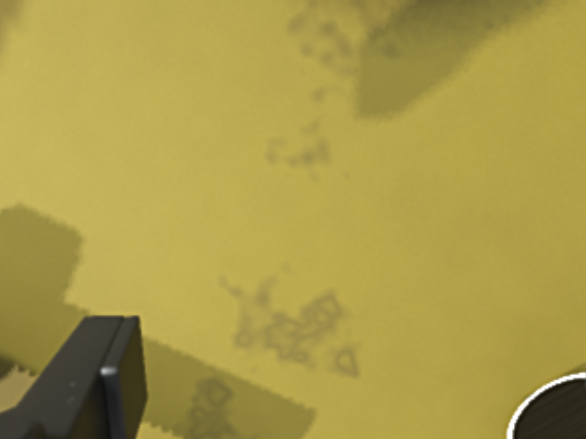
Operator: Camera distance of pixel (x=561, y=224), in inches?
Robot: about 6.5 inches
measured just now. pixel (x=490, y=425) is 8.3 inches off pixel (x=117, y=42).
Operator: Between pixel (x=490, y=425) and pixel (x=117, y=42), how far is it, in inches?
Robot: 8.3 inches
